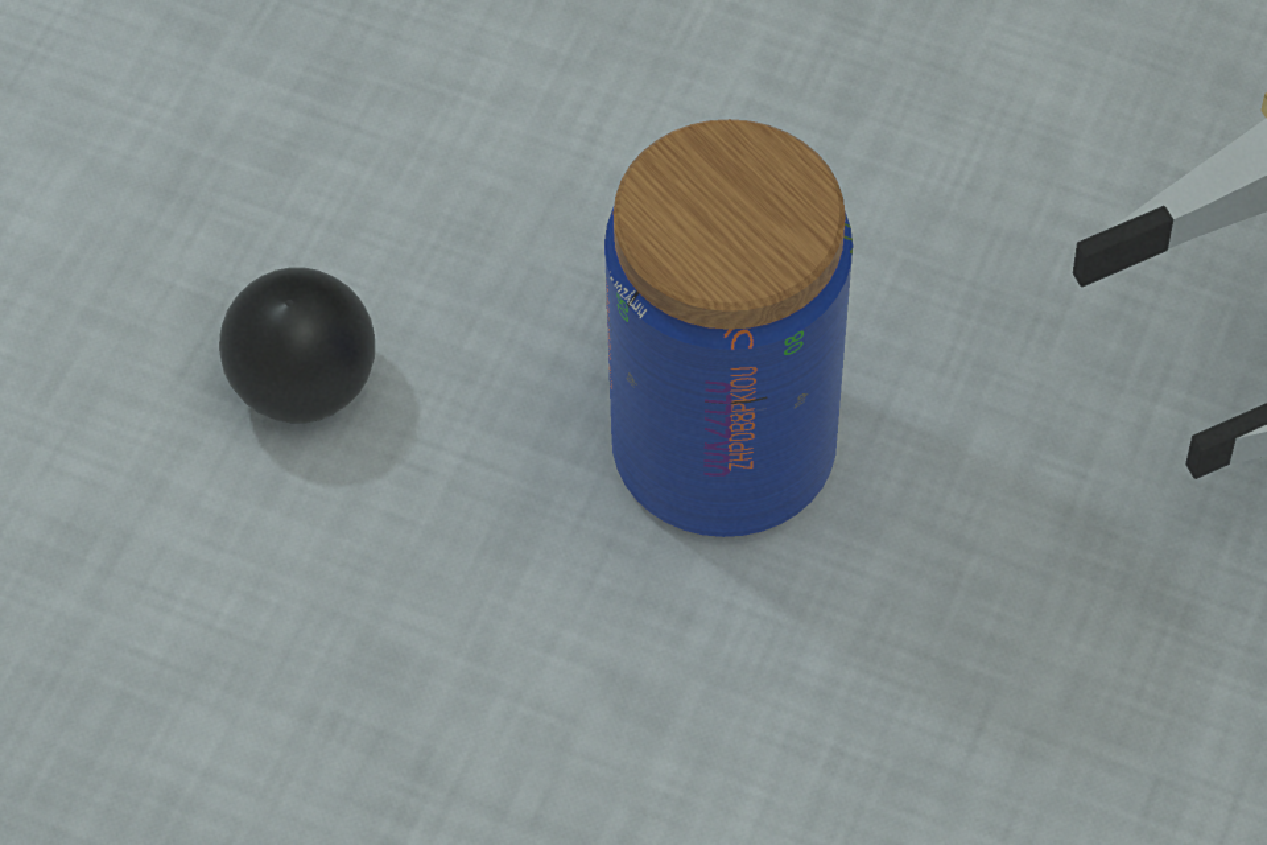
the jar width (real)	3 in
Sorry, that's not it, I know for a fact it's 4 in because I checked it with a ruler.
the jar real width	4 in
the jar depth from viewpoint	52 in
